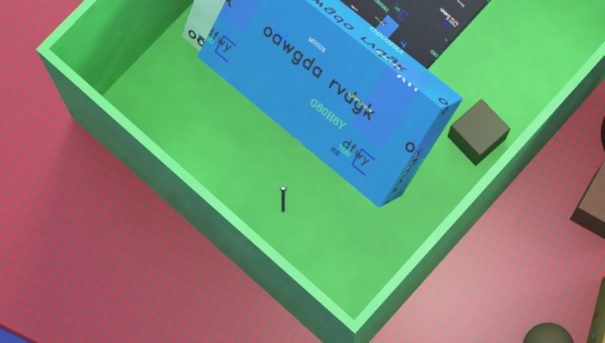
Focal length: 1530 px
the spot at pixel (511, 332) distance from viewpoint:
120 centimeters
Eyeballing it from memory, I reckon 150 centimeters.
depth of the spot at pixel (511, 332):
120 centimeters
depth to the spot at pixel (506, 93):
124.6 centimeters
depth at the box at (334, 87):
107.5 centimeters
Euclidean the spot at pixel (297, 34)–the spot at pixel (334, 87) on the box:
4.6 centimeters
